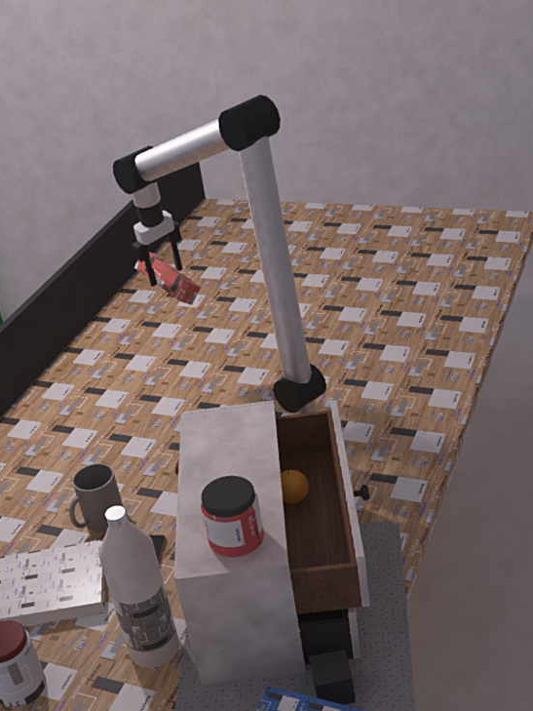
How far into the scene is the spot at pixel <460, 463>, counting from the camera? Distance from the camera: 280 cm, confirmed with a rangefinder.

280 cm from the camera.

